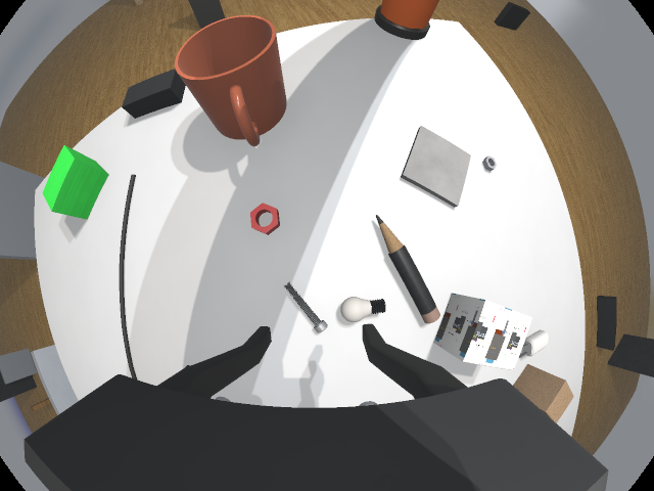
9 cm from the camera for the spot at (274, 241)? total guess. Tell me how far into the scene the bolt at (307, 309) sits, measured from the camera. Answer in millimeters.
220 mm
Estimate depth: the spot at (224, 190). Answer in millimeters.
233 mm
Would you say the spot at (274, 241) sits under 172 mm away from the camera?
no
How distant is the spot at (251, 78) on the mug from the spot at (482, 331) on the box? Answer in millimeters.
286 mm
